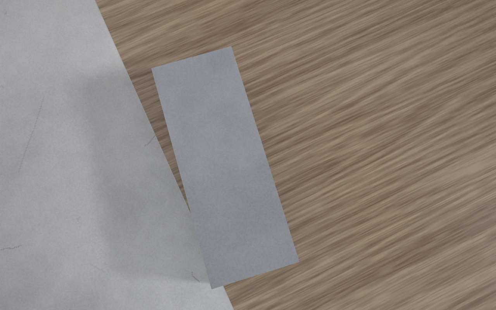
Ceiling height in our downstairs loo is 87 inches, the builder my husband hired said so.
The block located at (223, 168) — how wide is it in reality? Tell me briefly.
Maybe 1.5 inches.
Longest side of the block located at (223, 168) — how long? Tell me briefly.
Maybe 4 inches.
